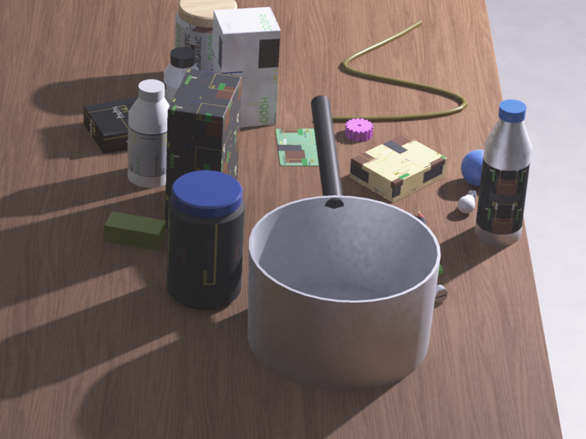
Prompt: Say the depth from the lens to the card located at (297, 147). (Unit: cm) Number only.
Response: 273

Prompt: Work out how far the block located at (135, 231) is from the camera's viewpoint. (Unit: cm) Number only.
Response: 252

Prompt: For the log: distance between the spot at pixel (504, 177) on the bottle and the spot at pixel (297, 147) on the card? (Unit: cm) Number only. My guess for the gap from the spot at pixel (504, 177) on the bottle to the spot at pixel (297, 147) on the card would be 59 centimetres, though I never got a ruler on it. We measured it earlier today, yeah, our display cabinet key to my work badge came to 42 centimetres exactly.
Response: 31

